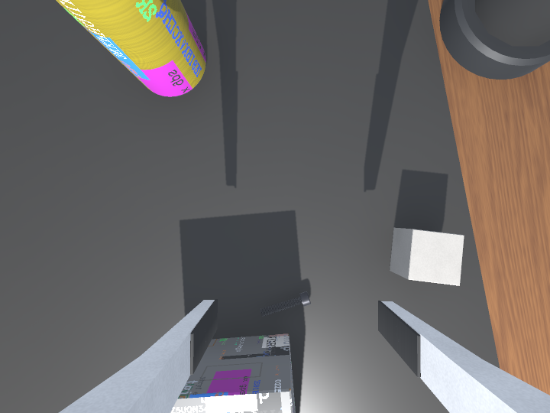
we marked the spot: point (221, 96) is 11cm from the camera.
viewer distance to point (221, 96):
11cm
